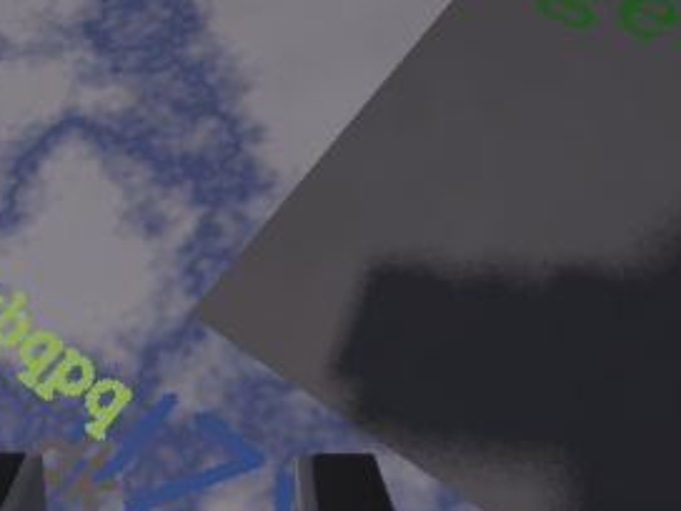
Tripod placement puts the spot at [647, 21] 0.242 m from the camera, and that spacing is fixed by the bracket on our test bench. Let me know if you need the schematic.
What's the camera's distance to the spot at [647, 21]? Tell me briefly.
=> The camera is 0.242 m from the spot at [647, 21].
